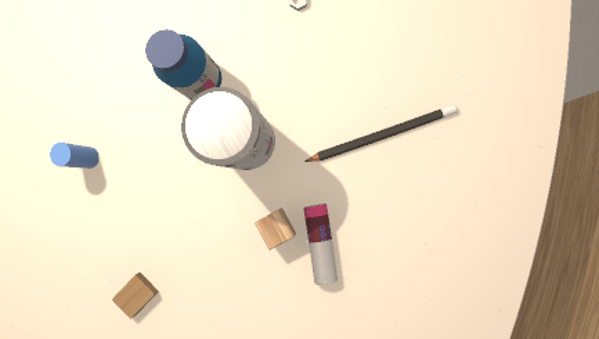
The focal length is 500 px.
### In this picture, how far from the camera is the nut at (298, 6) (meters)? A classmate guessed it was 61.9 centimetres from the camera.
Approx. 0.448 m

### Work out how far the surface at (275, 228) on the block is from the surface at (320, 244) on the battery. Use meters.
Approx. 0.042 m

